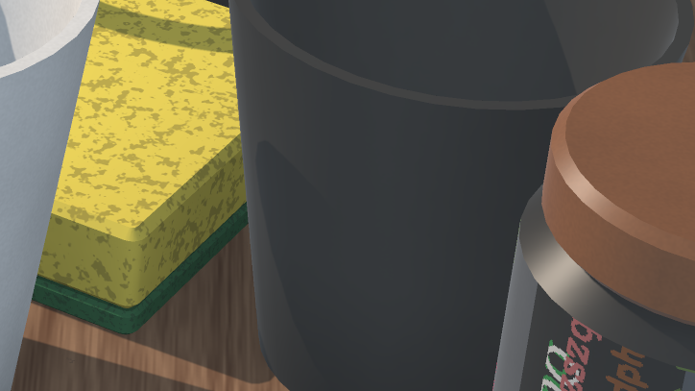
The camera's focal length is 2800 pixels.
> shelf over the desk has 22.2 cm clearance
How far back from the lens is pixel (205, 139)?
60 cm, roughly.
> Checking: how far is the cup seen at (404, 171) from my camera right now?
Around 51.7 cm.
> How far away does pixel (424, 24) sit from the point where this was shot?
Roughly 59.1 cm from the viewpoint.
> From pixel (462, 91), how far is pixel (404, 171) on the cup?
That's roughly 8.2 cm.
